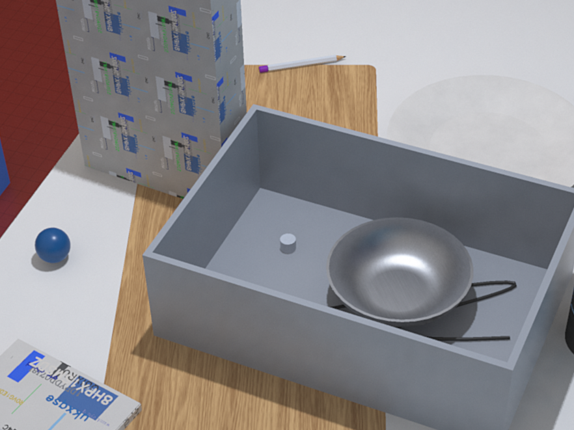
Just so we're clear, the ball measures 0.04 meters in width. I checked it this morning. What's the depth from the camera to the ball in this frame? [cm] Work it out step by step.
Real size = 4.0 cm (given)
Edges: (34, 243), (69, 247)
Apparent size = √((69 − 34)² + (247 − 243)²) = 35 px
Focal length ≈ 1300 px
Distance from the camera = focal length × real size / apparent size = 1300 × 4.0 / 35 = 148.6 cm
